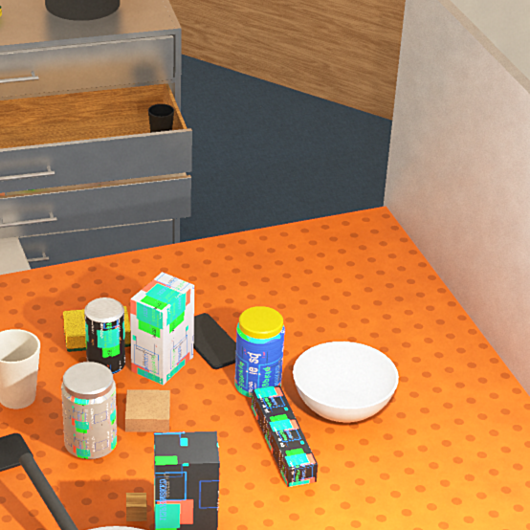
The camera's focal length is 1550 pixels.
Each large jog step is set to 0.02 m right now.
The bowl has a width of 0.17 m.
